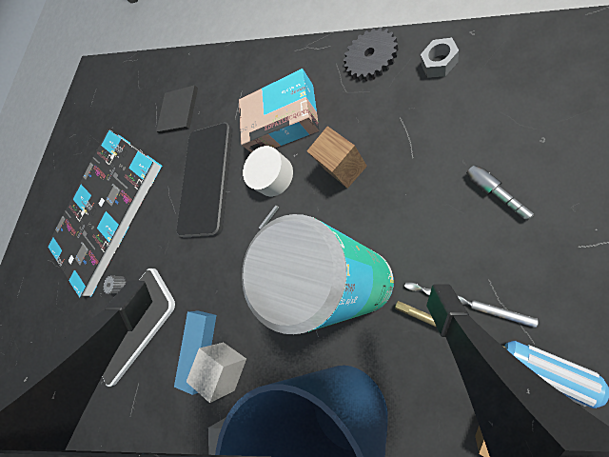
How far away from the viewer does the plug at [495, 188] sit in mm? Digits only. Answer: 201
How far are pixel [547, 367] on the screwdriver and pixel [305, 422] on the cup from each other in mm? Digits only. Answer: 167
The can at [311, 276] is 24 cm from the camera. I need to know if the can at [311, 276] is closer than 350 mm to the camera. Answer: yes
